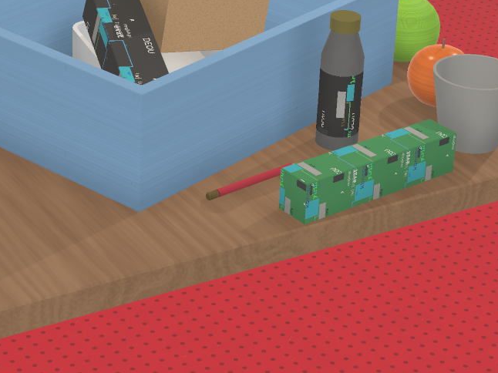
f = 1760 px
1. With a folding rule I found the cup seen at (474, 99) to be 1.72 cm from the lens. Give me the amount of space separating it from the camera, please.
That 1.72 cm doesn't fit this picture. I'd estimate 1.72 m.
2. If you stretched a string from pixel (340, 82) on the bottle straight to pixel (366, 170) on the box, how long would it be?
0.12 m
